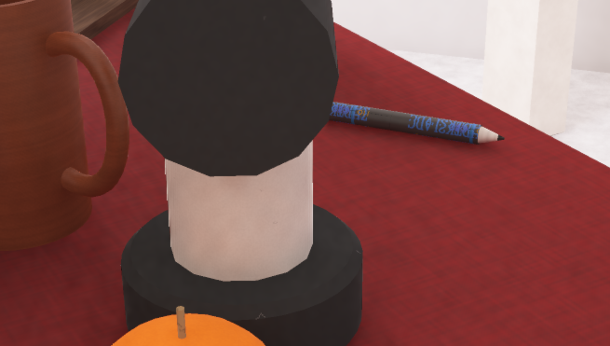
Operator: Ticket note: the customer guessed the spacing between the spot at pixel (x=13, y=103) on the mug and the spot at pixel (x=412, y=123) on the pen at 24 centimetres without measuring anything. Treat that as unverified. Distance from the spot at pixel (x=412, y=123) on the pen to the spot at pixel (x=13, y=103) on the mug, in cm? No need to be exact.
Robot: About 23 centimetres.
